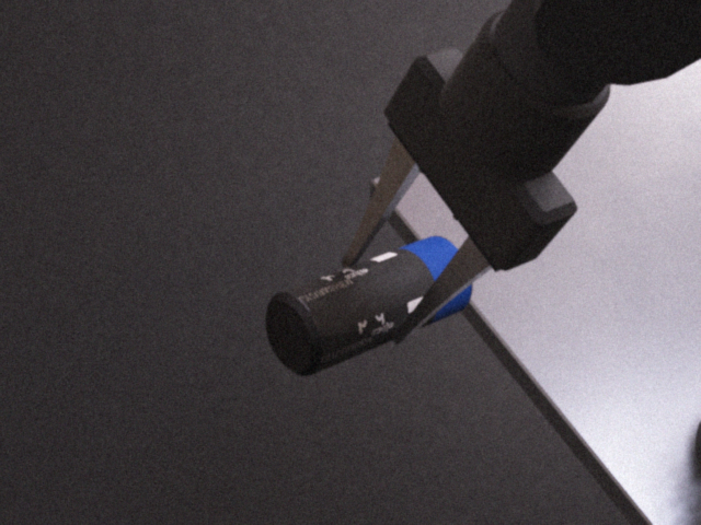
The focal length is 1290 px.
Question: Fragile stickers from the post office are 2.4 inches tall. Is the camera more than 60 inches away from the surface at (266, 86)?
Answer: yes

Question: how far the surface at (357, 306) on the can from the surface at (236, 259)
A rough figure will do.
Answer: 44 inches

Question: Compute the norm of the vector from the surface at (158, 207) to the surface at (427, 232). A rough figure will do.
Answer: 38 inches

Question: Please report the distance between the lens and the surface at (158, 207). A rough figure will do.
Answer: 76 inches

